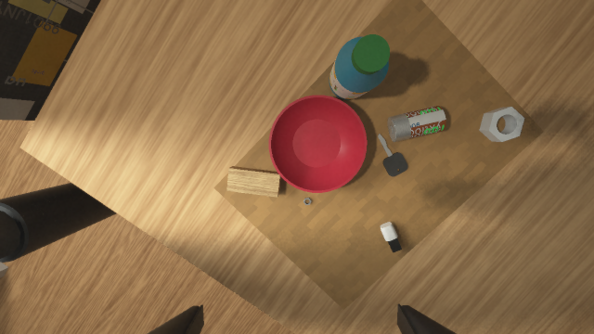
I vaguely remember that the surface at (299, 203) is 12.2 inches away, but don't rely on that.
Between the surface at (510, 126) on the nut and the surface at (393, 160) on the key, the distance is 5.9 inches.
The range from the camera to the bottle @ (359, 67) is 9.4 inches.
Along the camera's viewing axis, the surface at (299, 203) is 15.6 inches out.
